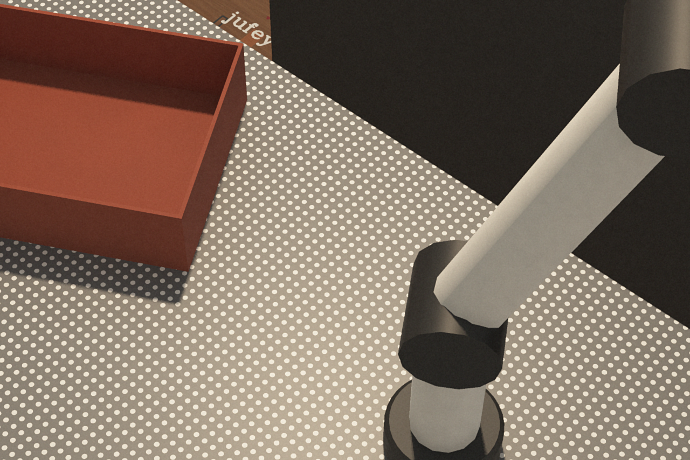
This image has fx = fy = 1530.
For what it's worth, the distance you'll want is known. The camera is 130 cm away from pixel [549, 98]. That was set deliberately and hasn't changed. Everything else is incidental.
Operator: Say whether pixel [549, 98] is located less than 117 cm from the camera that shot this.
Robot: no
